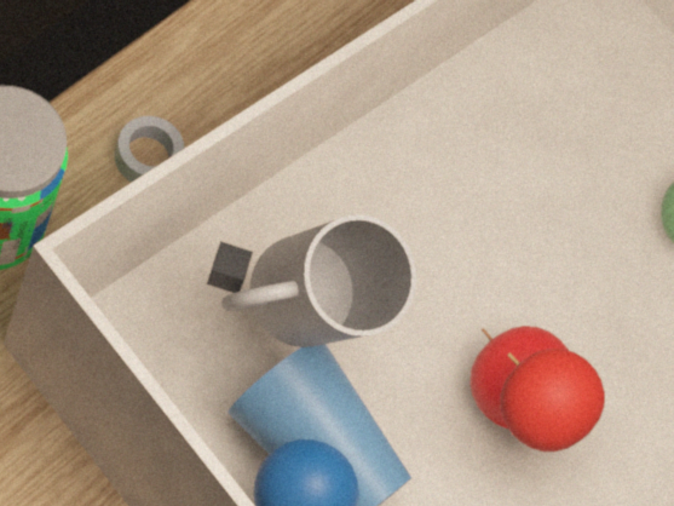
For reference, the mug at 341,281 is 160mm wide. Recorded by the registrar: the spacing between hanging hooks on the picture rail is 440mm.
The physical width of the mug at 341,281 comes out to 160mm.
